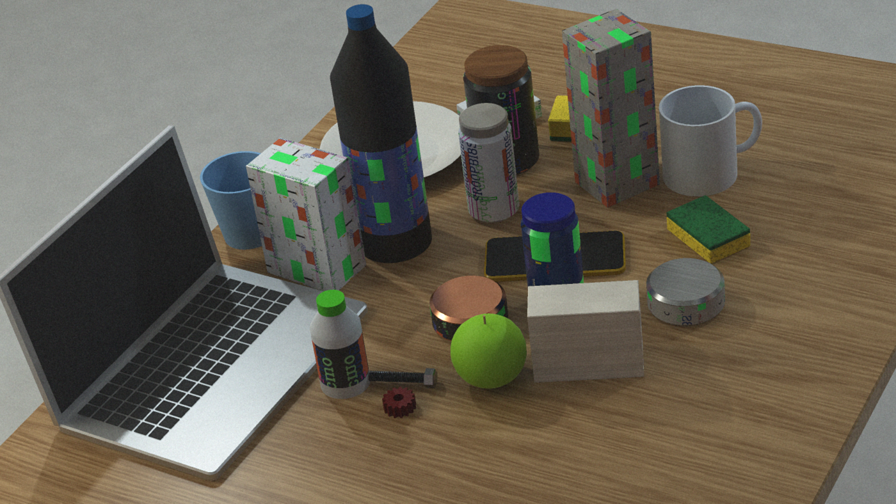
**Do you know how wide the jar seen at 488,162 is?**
6 cm

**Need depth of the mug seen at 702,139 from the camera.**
235 cm

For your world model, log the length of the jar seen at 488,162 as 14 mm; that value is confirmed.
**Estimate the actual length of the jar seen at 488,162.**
14 mm can't be right. It looks like about 14 cm.

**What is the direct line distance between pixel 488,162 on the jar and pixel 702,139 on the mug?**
25 cm

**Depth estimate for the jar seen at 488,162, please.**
234 cm

